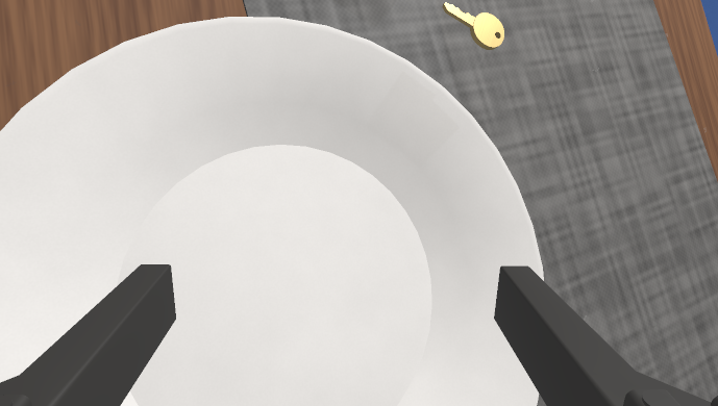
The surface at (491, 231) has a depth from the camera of 0.211 m.
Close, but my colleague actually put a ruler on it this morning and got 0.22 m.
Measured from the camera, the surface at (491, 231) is 0.22 m away.
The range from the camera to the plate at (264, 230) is 0.193 m.
